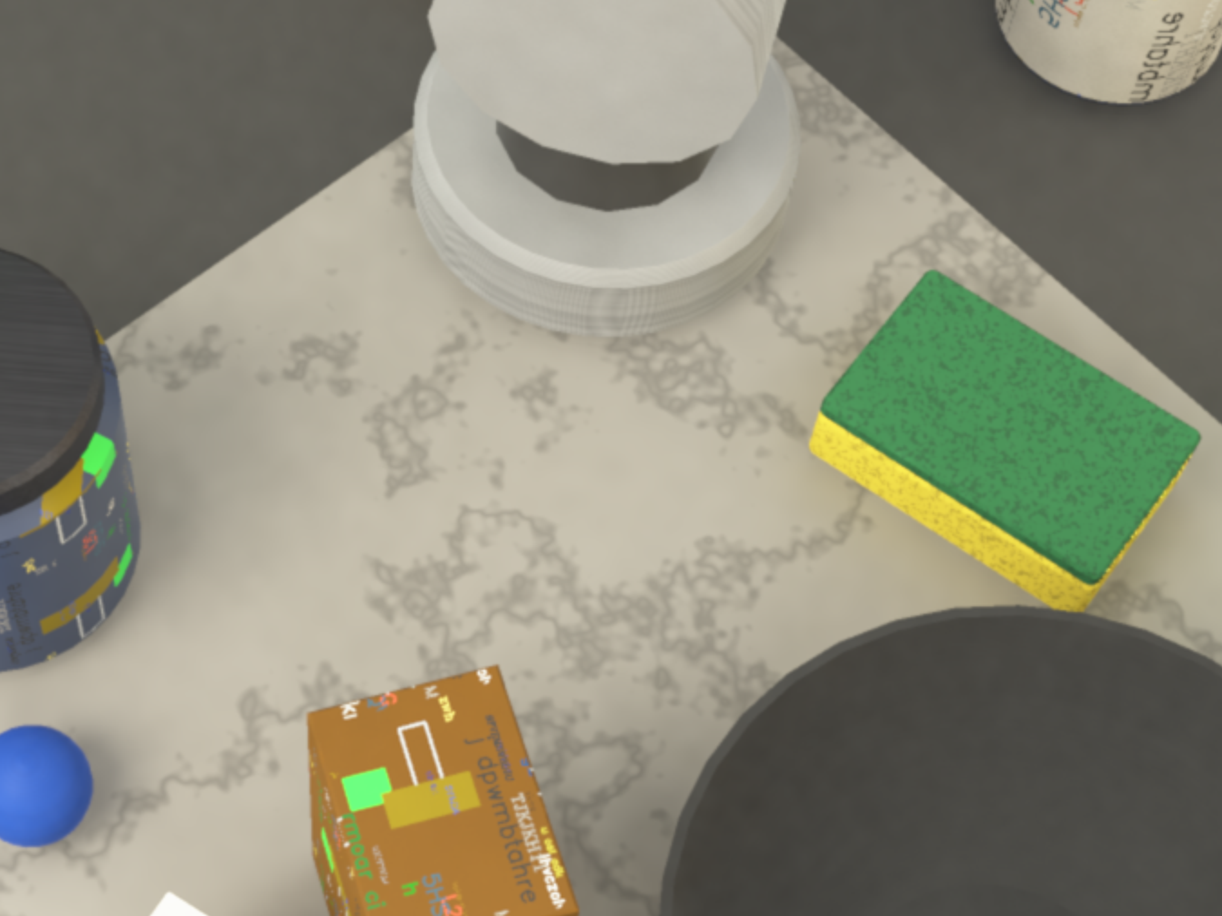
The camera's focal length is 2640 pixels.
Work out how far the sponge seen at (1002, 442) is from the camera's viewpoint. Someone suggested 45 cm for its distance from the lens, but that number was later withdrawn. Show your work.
Physical size: about 6.5 cm
Edge pixels: (940, 533), (1059, 347)
Apparent size = sqrt((1059 - 940)^2 + (533 - 347)^2) = 221 px
Depth = focal length * physical size / apparent size = 2640 * 6.5 / 221 = 77.6 cm
